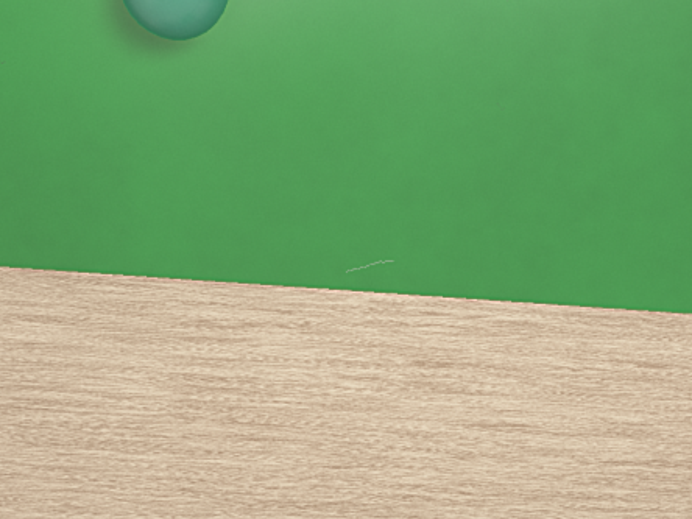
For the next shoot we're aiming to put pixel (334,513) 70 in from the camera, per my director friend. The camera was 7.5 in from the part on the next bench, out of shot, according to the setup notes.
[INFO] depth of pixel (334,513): 67.1 in
